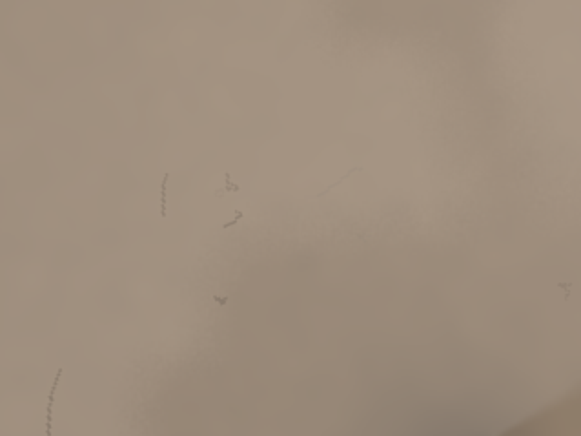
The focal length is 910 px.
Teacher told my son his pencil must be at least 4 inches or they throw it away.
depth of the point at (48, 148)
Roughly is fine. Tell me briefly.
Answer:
Around 8 inches.
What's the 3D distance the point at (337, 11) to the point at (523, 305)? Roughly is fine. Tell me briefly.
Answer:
Around 3 inches, point to point.
